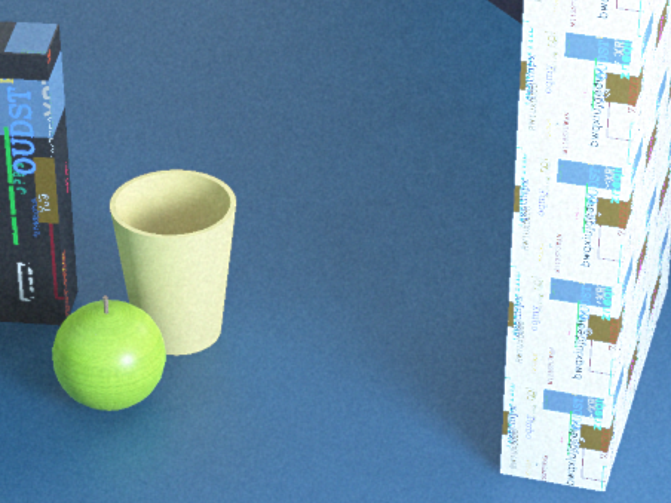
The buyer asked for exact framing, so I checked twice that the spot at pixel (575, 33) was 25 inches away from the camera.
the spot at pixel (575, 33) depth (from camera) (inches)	25
